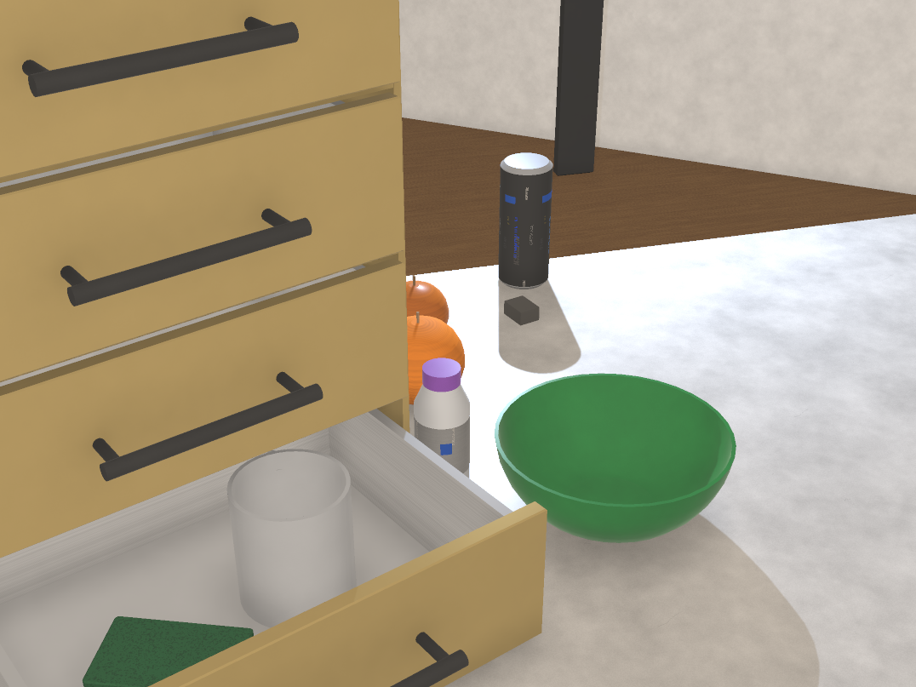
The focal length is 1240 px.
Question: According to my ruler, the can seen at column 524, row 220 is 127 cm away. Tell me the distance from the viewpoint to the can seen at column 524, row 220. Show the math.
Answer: Depth = 127.0 cm (given)
There's nothing to calculate: the depth is 127.0 cm.
